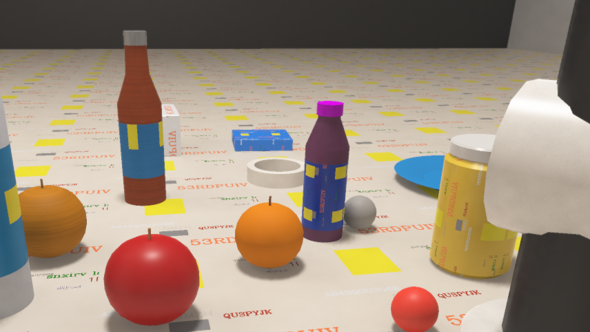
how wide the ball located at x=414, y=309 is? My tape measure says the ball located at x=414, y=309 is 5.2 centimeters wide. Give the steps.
True span = 5.2 cm (your figure)
So the width is 5.2 cm.
